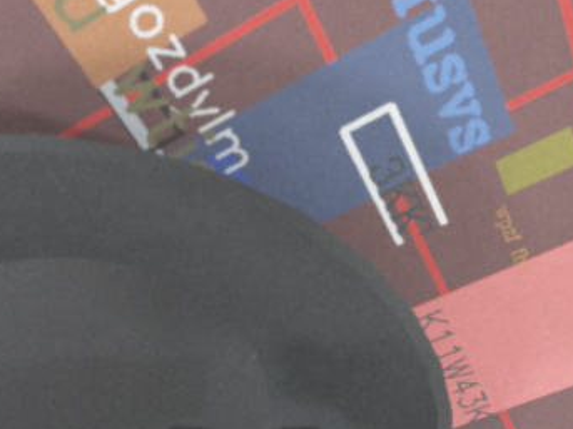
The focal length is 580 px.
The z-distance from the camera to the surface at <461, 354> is 157 mm.
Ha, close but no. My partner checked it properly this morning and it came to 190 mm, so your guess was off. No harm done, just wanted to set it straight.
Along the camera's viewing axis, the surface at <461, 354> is 190 mm out.
